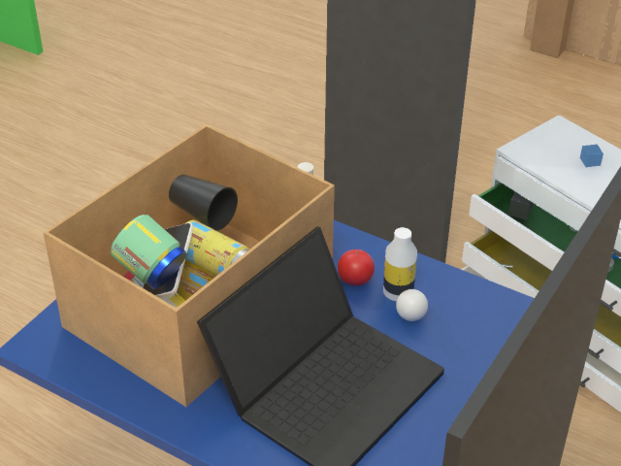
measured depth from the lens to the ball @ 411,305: 1.9 m.
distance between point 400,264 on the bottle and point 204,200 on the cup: 0.4 m.
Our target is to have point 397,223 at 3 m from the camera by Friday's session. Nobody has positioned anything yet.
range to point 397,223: 3.2 m.
